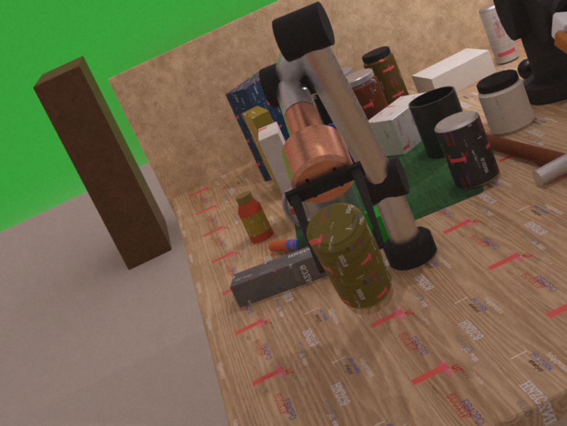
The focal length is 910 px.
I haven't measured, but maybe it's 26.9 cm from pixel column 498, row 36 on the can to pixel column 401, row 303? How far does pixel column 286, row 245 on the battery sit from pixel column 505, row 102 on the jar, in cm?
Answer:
46.3
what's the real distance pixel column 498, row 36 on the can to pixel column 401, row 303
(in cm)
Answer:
102.8
